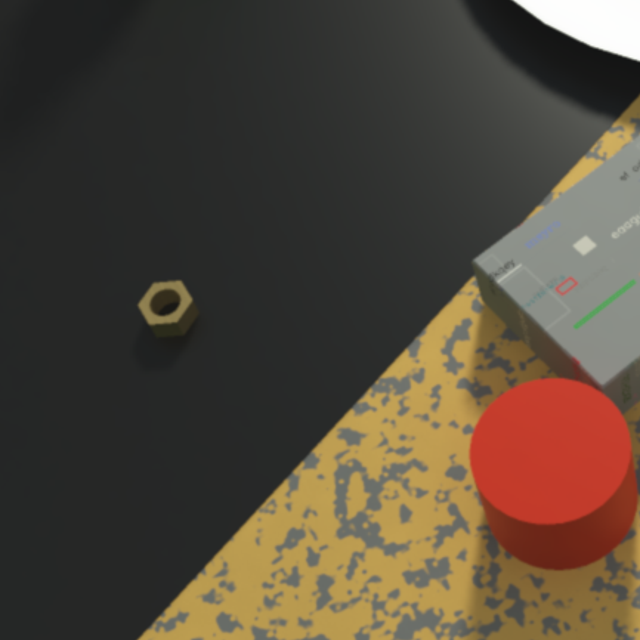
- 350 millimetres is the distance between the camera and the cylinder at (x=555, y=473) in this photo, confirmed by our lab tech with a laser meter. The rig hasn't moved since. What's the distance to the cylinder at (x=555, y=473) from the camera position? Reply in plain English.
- The cylinder at (x=555, y=473) sits 350 millimetres from the camera.
